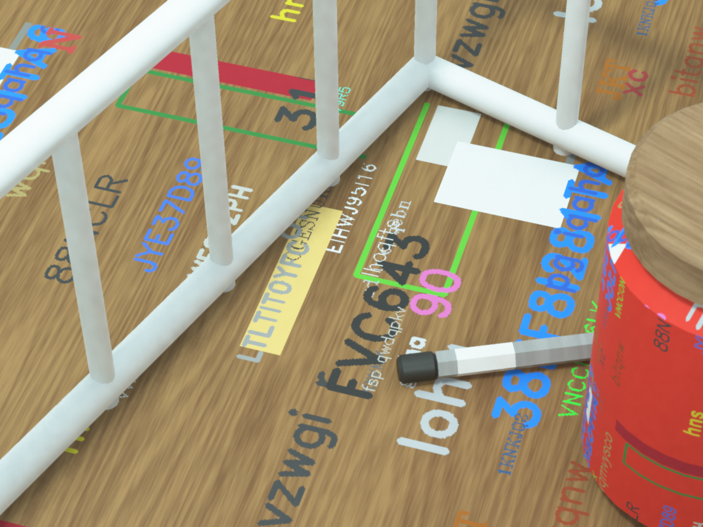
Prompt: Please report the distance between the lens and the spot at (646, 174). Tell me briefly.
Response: Looks like 431 millimeters.

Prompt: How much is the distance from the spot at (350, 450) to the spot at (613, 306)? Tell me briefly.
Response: About 95 millimeters.

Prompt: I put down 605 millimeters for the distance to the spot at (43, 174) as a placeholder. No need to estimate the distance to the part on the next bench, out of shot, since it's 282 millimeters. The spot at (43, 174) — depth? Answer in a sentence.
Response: It's about 579 millimeters away.

